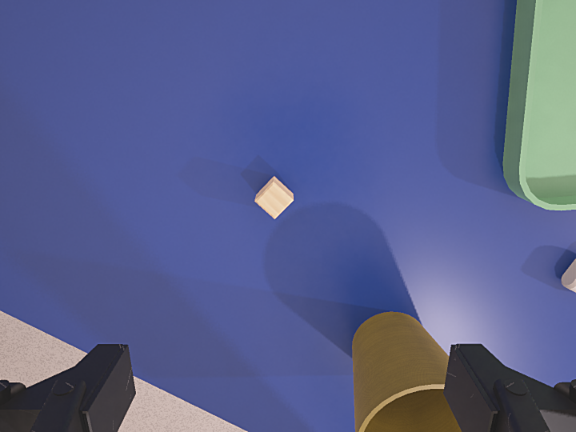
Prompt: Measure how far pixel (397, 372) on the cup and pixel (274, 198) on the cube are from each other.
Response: Approximately 5.3 in.

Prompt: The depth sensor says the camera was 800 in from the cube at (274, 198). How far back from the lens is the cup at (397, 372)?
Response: Approximately 9.5 in.

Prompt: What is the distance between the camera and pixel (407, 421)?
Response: Approximately 11.6 in.

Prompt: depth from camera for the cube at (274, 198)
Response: 800 in can't be right. It looks like about 10.6 in.

